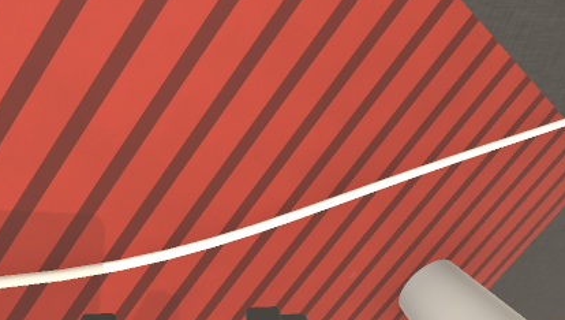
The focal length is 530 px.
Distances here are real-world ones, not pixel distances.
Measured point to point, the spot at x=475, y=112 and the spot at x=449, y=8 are 3 in apart.
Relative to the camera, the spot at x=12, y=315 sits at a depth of 9 in.
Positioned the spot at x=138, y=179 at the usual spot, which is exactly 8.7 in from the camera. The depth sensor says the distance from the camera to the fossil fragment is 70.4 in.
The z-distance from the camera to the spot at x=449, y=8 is 10 in.
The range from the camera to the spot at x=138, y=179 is 8.7 in.
